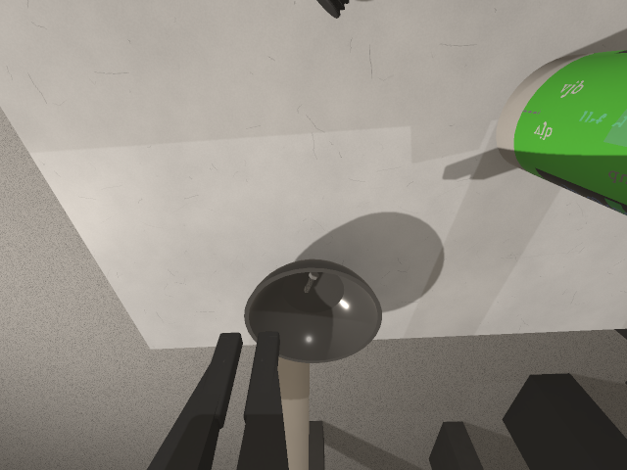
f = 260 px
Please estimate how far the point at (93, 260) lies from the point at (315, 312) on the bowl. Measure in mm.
Approx. 1635 millimeters
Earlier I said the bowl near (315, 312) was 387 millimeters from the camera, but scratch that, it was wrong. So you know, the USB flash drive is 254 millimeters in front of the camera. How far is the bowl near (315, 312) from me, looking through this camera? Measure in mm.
Approx. 210 millimeters
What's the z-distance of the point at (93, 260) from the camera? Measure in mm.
Approx. 1365 millimeters
